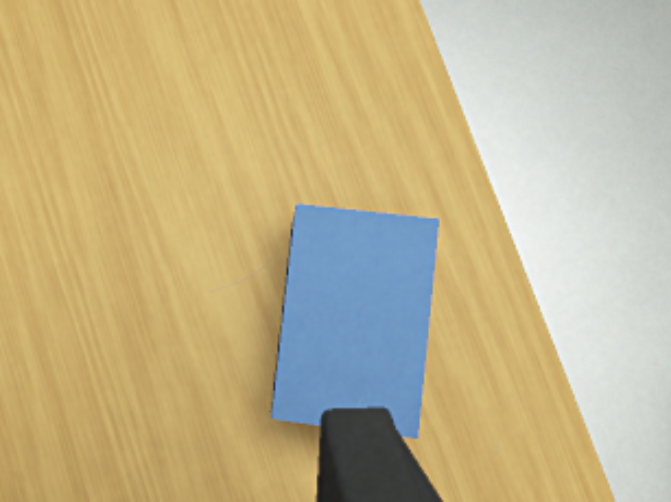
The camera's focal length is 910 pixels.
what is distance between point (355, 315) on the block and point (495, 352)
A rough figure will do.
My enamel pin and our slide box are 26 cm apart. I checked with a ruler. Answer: 5 cm.
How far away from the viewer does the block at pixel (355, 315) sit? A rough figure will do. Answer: 21 cm.
